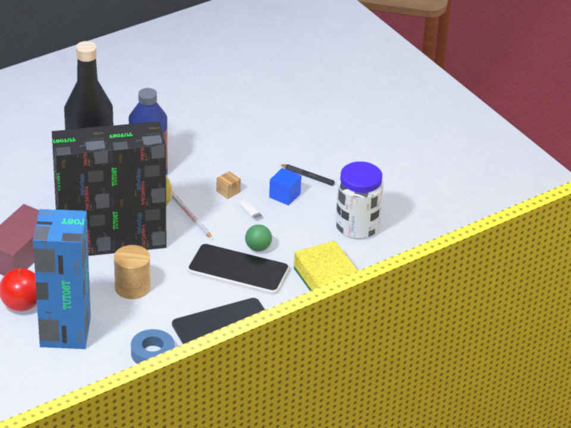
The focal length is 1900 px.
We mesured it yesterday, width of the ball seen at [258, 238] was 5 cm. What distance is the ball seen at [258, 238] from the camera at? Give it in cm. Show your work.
True size: about 5.0 cm (your figure)
Opposite edges: (245, 237), (272, 237)
Size in the image = 272 - 245 = 27 px
Distance = focal length * true size / size in the image = 1900 * 5.0 / 27 = 351.9 cm
